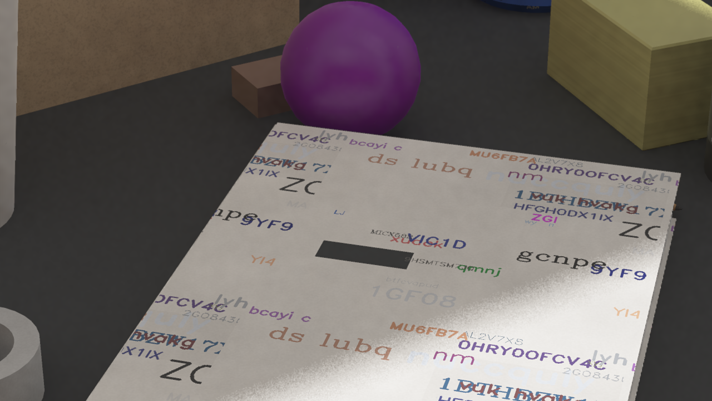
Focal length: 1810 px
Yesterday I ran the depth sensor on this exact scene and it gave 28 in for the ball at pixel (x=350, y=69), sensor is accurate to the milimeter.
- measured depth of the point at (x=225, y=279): 24 in
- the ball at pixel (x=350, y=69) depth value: 28 in
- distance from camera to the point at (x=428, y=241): 25 in
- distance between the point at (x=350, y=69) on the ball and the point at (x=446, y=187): 3 in
